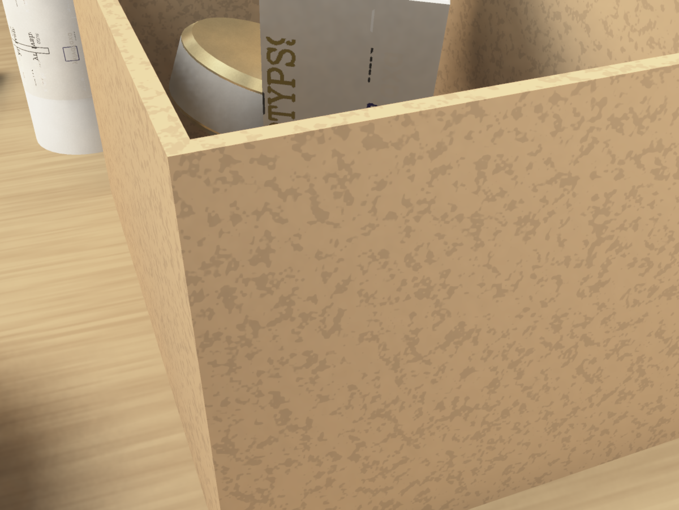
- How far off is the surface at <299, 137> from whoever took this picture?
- about 20.3 cm
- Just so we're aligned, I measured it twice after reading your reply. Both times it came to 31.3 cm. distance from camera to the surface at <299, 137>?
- 31.3 cm
